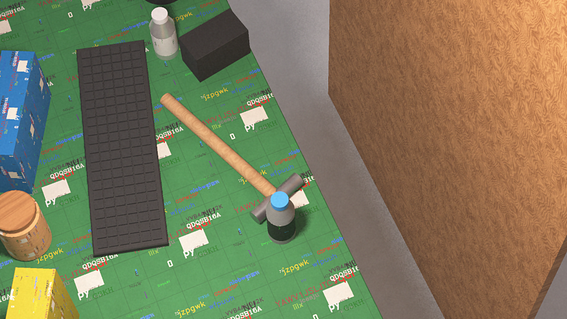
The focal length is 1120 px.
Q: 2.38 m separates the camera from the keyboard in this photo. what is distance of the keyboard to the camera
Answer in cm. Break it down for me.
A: Distance from the camera = 238.0 cm (given)
Answer: 238.0 cm
